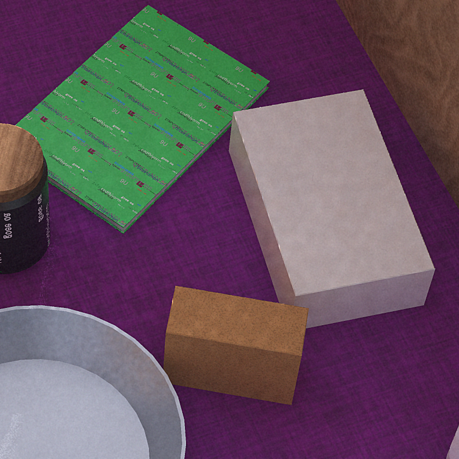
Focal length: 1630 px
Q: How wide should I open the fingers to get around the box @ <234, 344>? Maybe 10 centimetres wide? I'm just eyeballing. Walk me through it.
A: Distance ≈ 127.1 cm
Edges: (165, 333), (301, 356)
Size in the image = √((301 - 165)² + (356 - 333)²) = 138 px
Actual size = distance · size in the image / focal length = 127.1 · 138 / 1630 = 10.8 cm
